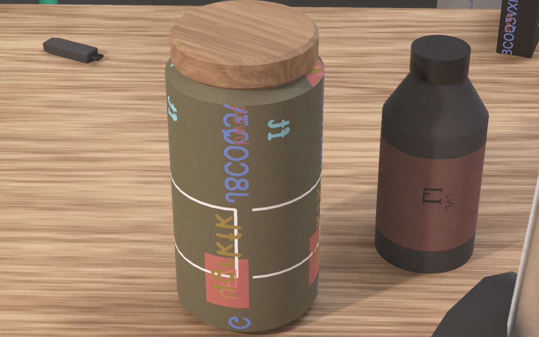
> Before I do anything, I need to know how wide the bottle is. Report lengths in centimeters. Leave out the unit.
5.4
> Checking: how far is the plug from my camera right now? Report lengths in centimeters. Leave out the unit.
82.4
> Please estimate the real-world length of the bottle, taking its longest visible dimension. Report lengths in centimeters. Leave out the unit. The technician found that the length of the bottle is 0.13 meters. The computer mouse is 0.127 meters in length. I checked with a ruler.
13
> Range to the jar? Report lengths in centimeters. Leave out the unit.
51.2
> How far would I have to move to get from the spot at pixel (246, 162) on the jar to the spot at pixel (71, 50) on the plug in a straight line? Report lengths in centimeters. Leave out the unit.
35.9
